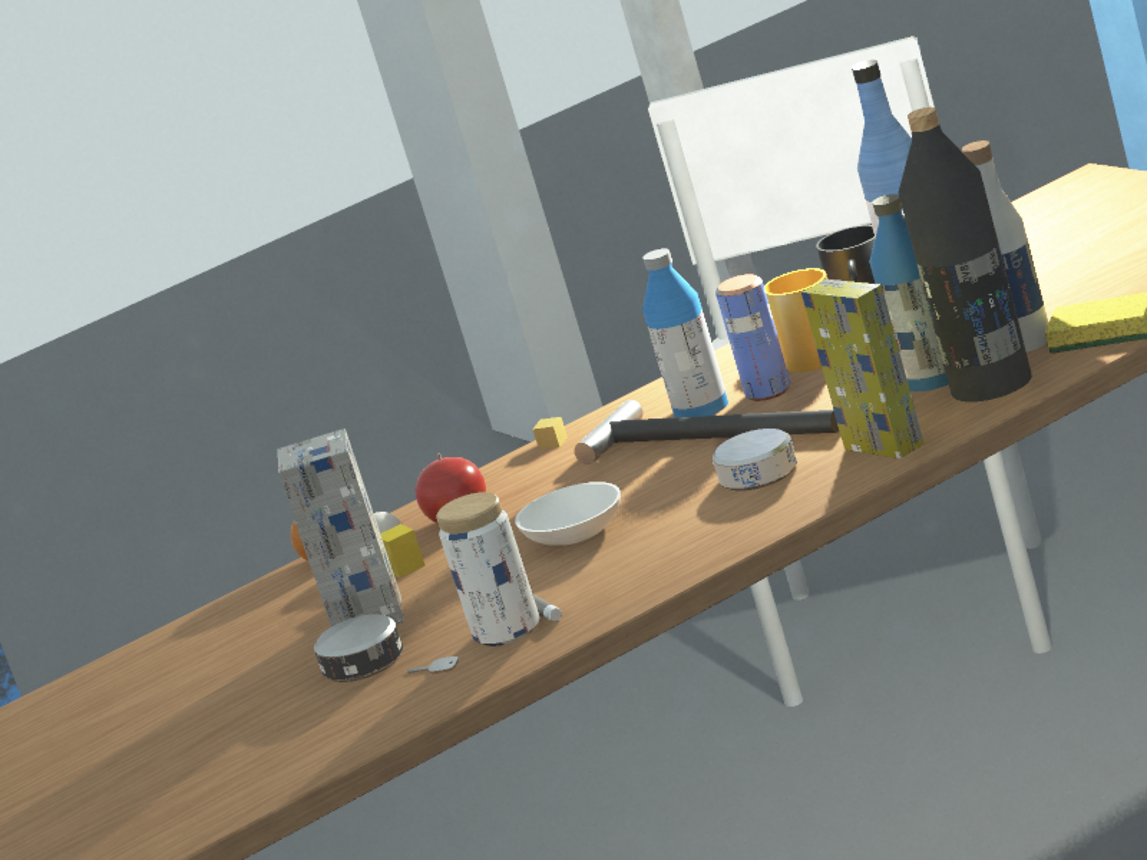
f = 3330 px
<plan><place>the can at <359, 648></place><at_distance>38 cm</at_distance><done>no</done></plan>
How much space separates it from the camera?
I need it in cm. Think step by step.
True span ≈ 8.2 cm
Edge pixels: (319, 661), (398, 634)
Apparent span = √((398 − 319)² + (661 − 634)²) = 83 px
Distance from the camera = focal length × true span / apparent span = 3330 × 8.2 / 83 = 329.0 cm
